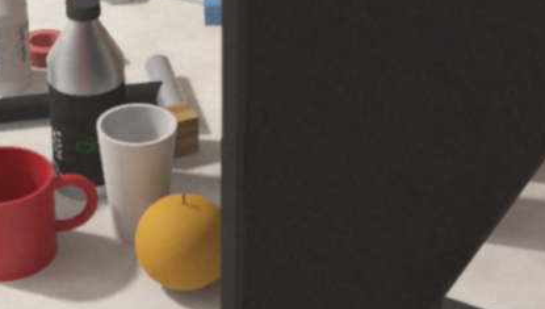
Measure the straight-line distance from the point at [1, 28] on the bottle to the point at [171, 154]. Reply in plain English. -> Approximately 0.296 m.
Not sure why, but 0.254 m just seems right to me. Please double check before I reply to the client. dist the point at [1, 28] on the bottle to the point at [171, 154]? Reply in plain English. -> 0.296 m or so.
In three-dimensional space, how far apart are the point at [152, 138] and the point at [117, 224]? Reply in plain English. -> Around 0.078 m.
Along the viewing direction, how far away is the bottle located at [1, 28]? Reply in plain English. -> It's about 1.446 m away.
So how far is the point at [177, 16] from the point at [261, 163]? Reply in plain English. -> 0.934 m
